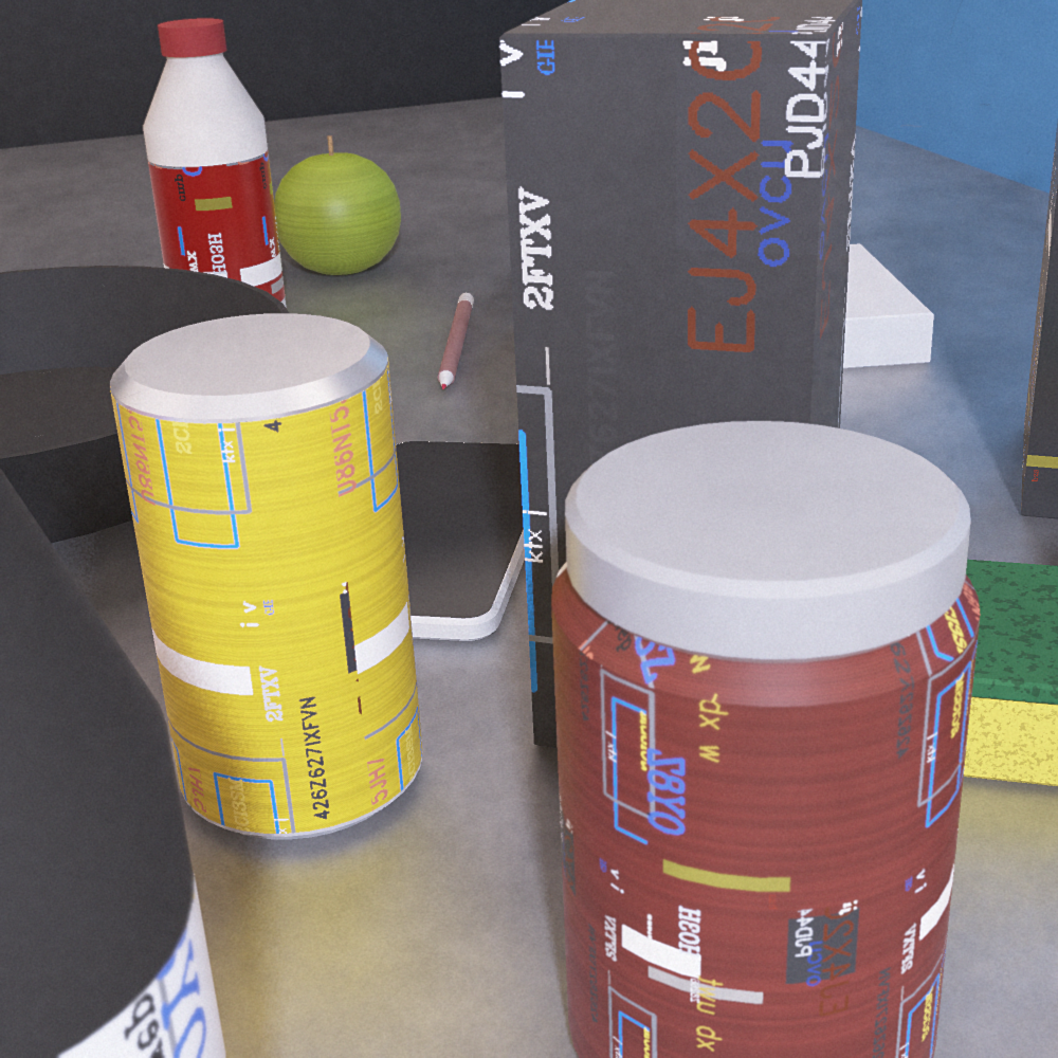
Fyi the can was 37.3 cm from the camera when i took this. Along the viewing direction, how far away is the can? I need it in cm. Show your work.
Depth ≈ 37.3 cm (given)
No estimate is needed, so the answer is 37.3 cm.
